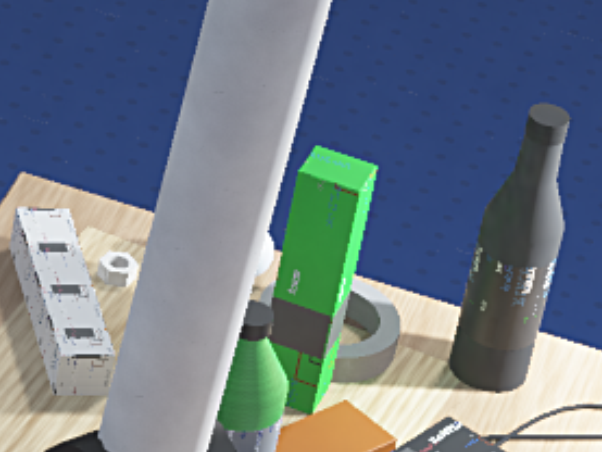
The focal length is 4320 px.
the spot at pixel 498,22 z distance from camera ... 5.24 meters.
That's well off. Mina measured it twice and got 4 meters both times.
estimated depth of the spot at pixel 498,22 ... 4 meters.
